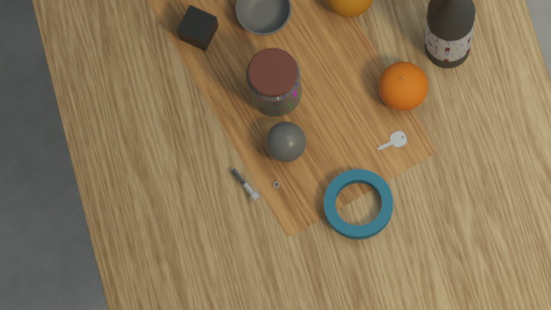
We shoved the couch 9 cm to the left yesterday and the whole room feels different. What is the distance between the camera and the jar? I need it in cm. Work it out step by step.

Real size ≈ 8.3 cm
Edge pixels: (248, 87), (299, 77)
Size in pixels = sqrt((299 - 248)^2 + (87 - 77)^2) = 52 px
Focal length ≈ 2120 px
Depth = focal length * real size / size in pixels = 2120 * 8.3 / 52 = 338.4 cm
